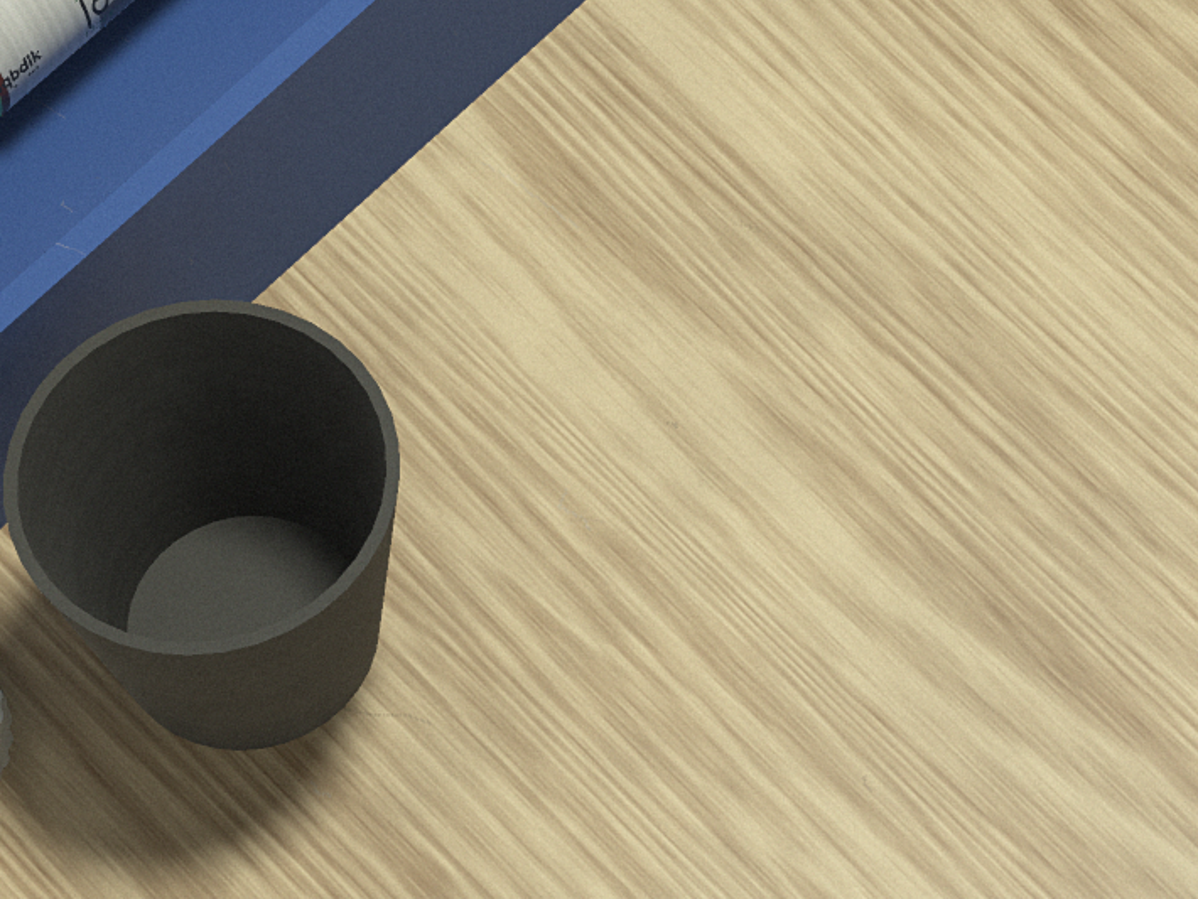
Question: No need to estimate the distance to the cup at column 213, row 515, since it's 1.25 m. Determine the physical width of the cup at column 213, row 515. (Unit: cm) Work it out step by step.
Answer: Distance from the camera ≈ 125.0 cm (as stated)
Opposite edges: (82, 639), (376, 383)
Size in pixels = sqrt((376 - 82)^2 + (639 - 383)^2) = 390 px
Focal length ≈ 5780 px
Real size = distance from the camera * size in pixels / focal length = 125.0 * 390 / 5780 = 8.4 cm
